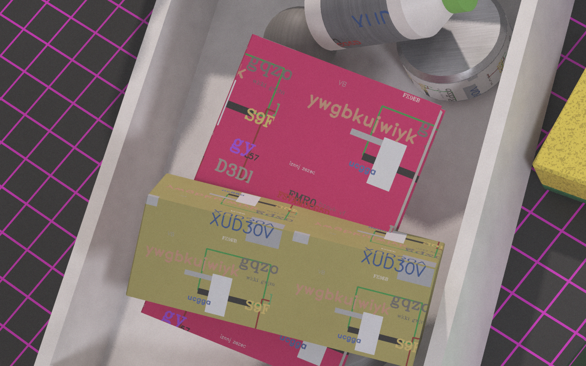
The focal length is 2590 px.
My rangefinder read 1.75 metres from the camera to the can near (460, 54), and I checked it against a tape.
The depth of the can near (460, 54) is 1.75 metres.
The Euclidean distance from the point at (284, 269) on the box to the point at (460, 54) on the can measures 0.23 metres.
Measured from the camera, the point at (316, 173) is 1.67 metres away.
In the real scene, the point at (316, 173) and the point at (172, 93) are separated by 0.19 metres, point to point.
